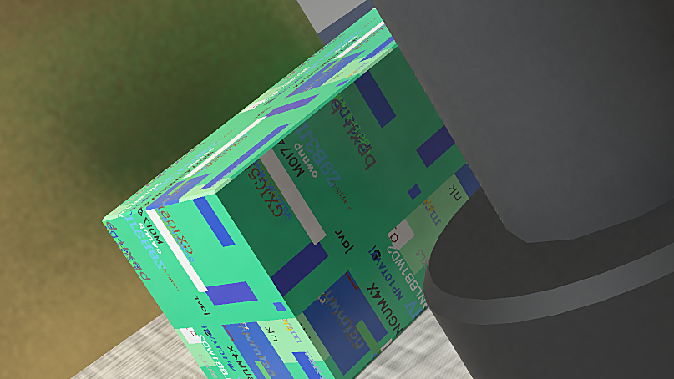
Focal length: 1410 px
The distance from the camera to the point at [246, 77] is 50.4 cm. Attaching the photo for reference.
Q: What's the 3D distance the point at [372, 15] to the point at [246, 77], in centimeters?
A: 8.7 centimeters
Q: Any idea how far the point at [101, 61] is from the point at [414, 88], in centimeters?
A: 15.7 centimeters
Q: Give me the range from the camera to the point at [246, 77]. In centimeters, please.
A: 50.4 centimeters
